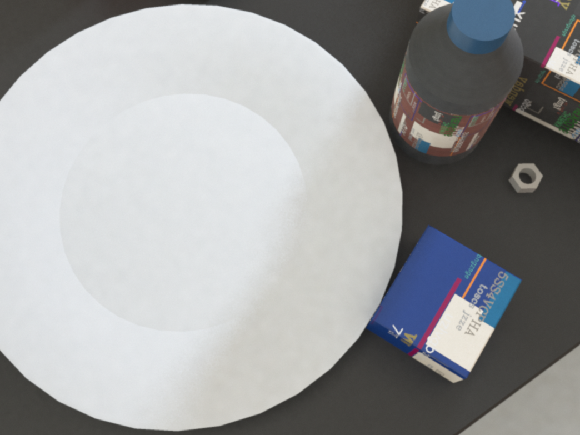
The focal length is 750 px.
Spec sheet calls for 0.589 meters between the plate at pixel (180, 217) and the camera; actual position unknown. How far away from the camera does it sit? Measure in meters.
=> Somewhere near 0.46 meters.
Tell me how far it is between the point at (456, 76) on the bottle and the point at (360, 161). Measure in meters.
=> Straight line: 0.097 meters.
